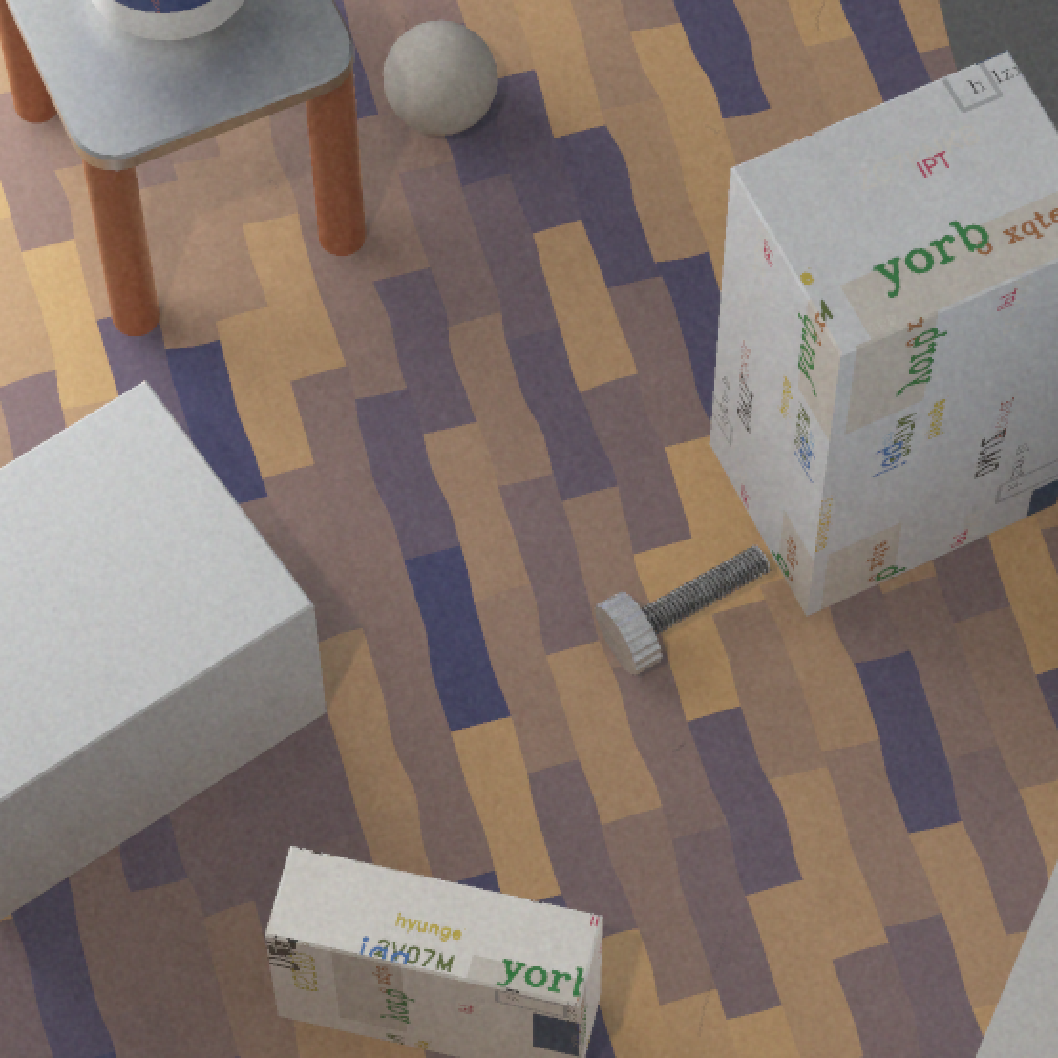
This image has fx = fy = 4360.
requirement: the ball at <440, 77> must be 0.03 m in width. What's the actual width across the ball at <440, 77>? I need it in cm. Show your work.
Depth ≈ 136.8 cm
Opposite edges: (384, 78), (495, 78)
Size in pixels = 495 - 384 = 111 px
Real size = depth * size in pixels / focal length = 136.8 * 111 / 4360 = 3.5 cm
